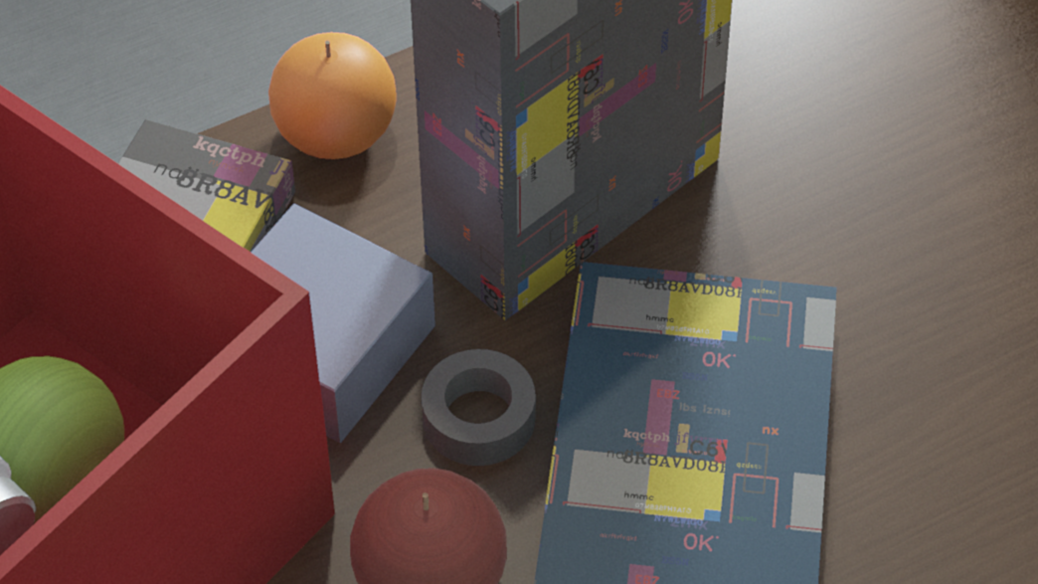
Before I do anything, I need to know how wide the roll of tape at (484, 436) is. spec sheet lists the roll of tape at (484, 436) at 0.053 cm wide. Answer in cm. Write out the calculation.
0.053 cm can't be right, so I'll go by the picture.
Distance ≈ 117.5 cm
Edges: (422, 407), (534, 407)
Size in pixels = 534 − 422 = 112 px
Focal length ≈ 2510 px
True size = distance × size in pixels ÷ focal length = 117.5 × 112 ÷ 2510 = 5.2 cm
